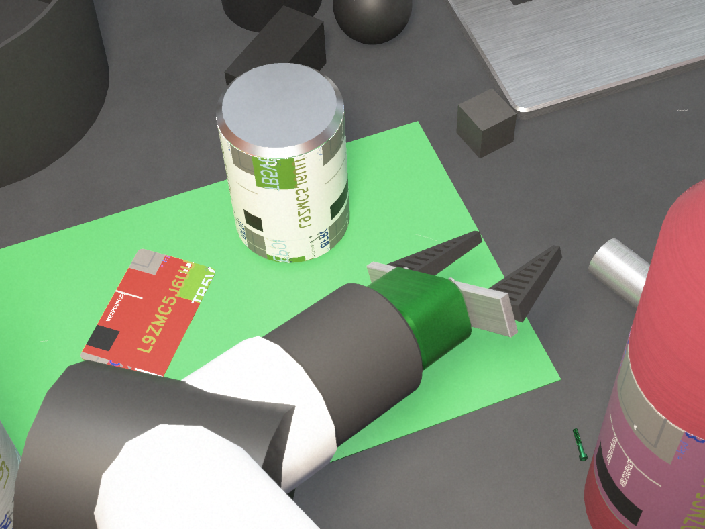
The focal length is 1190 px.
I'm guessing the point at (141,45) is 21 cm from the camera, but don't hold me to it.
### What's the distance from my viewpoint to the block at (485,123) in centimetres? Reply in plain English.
Around 78.1 cm.

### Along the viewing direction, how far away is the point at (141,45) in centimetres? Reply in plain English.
That's 87.2 cm.

